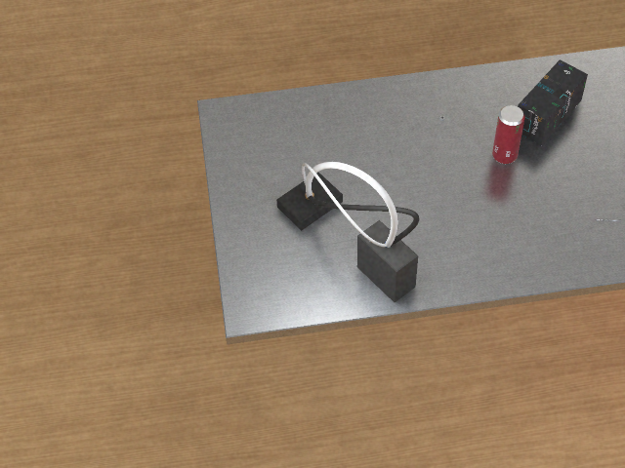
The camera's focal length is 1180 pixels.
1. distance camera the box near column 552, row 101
2.4 m.
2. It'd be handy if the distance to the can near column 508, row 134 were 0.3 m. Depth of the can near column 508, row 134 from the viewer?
2.4 m.
